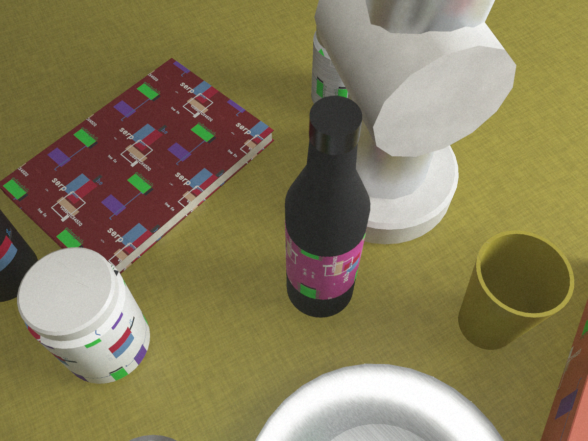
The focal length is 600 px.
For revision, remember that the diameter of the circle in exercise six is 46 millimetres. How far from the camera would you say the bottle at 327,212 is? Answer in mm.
387

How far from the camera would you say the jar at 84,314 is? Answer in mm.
403

